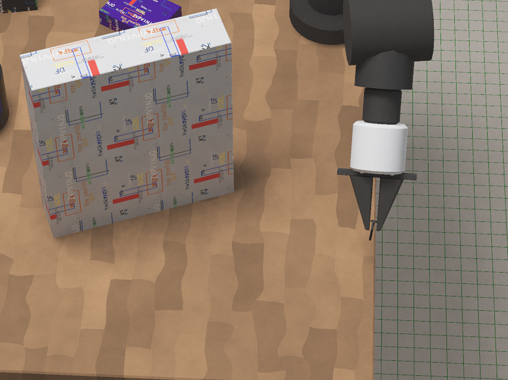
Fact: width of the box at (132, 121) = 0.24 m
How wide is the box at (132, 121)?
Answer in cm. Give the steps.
Real size ~ 24.0 cm (as stated)
So the width is 24.0 cm.
